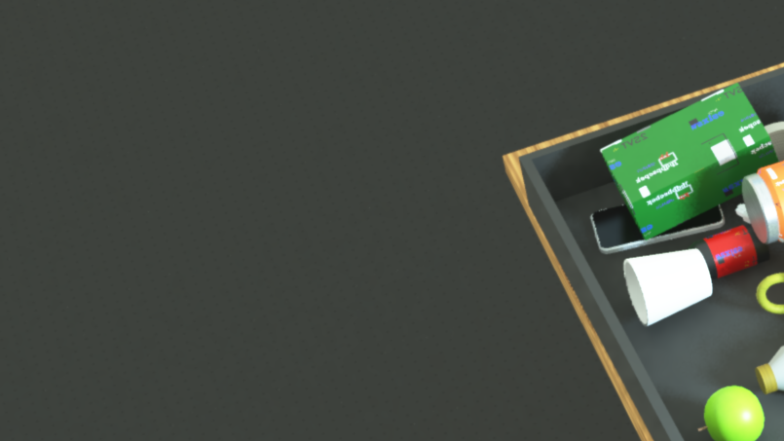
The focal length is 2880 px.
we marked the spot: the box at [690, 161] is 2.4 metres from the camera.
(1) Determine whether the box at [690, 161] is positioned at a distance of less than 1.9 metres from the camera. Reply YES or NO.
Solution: NO
